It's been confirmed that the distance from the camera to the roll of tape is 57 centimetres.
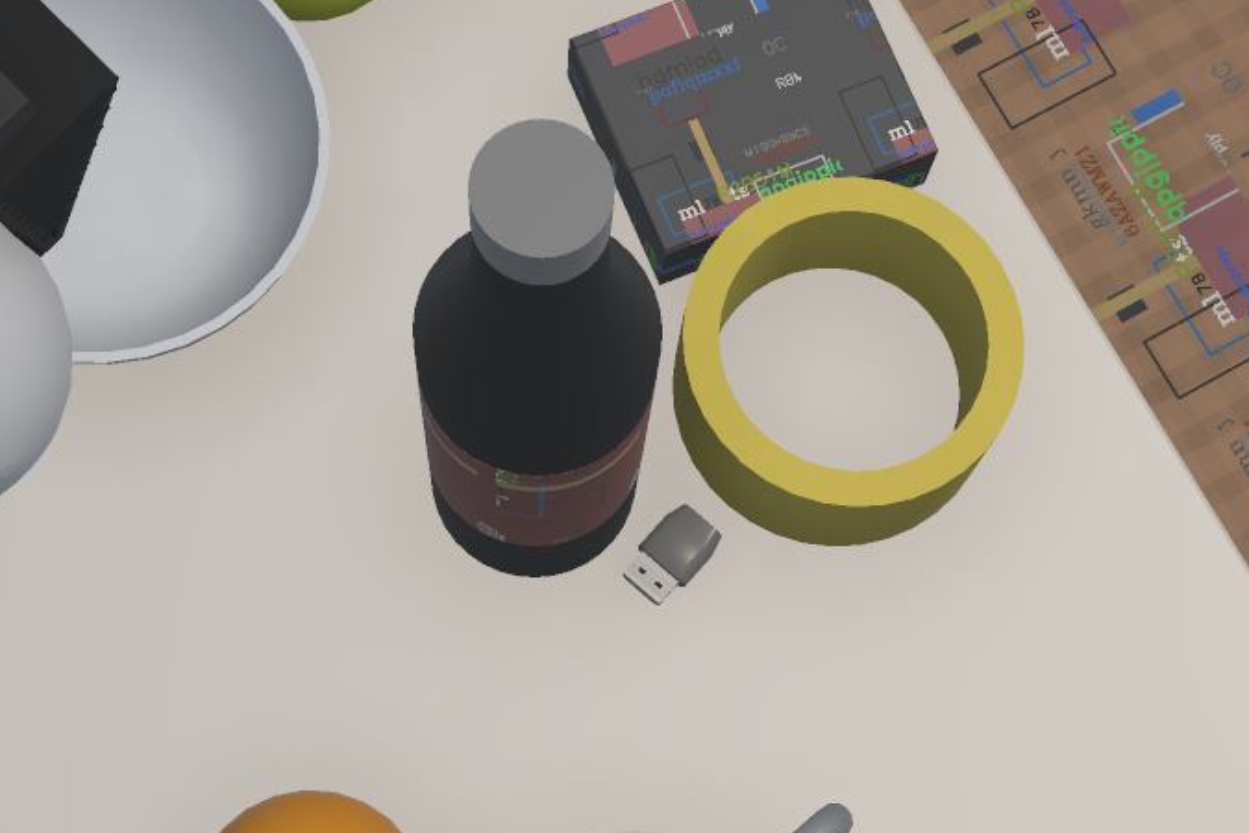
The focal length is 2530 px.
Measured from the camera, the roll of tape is 57 centimetres away.
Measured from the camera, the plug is 56 centimetres away.
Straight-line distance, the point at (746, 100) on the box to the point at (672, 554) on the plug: 10 centimetres.
